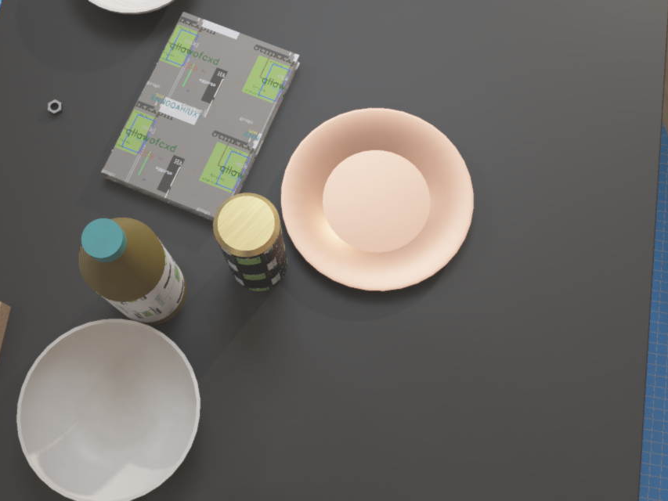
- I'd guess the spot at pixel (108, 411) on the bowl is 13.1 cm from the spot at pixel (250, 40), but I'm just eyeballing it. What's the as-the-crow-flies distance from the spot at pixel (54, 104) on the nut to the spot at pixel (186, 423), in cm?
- 34.5 cm.
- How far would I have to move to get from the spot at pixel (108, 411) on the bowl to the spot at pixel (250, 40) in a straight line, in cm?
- 38.1 cm.
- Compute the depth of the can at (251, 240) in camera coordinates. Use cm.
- 65 cm.
